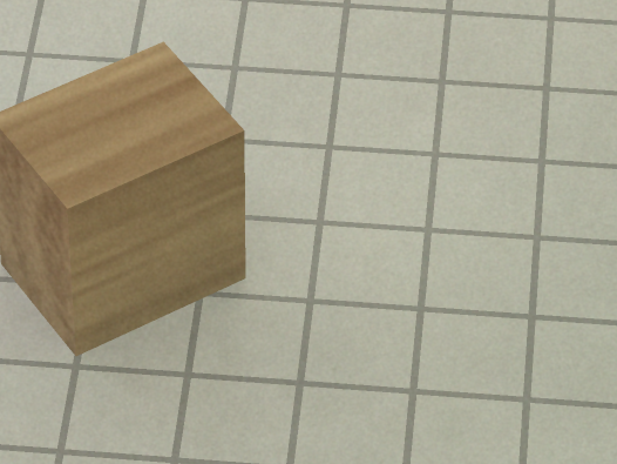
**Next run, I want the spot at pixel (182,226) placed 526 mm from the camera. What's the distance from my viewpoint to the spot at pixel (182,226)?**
602 mm

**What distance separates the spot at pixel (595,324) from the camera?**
614 mm

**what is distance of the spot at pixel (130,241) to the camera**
596 mm

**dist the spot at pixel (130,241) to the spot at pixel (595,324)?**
82 mm

